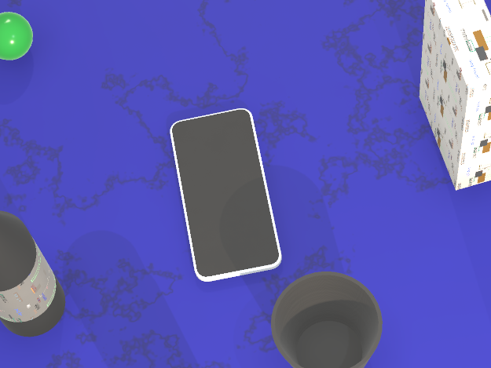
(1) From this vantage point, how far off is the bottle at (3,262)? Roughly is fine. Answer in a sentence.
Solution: The bottle at (3,262) sits about 1.06 m away.
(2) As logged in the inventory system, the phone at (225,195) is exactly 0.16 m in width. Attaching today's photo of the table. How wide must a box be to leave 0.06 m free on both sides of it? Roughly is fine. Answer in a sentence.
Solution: It works out to 0.28 m.
